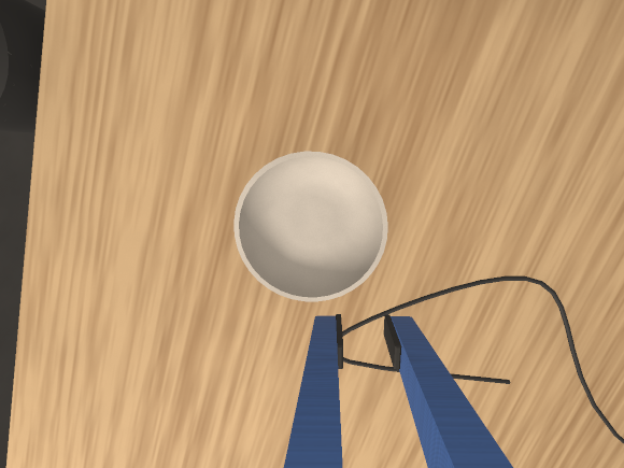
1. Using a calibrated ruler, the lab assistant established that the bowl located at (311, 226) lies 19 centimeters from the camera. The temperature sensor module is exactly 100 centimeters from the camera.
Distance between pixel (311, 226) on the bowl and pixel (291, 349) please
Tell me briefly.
8.3 centimeters
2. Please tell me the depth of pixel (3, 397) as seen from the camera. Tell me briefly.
The depth is 40.8 centimeters.
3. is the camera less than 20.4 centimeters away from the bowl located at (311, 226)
Yes.
